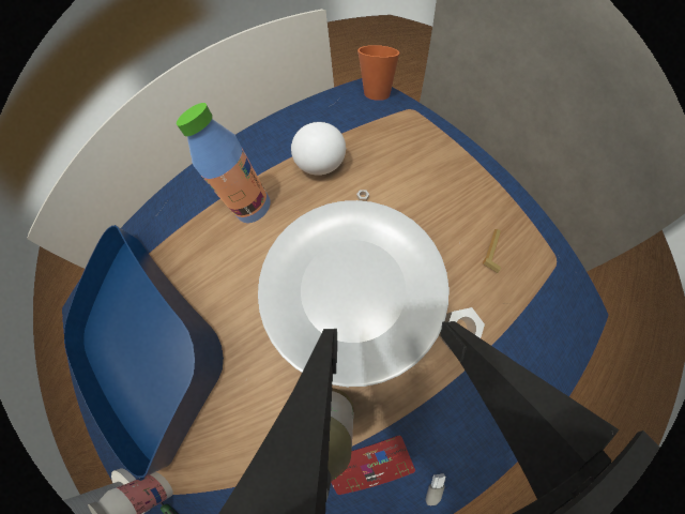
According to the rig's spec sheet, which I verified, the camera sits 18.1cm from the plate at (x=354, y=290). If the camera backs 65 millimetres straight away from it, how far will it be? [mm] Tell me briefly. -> That would be 246 millimetres.
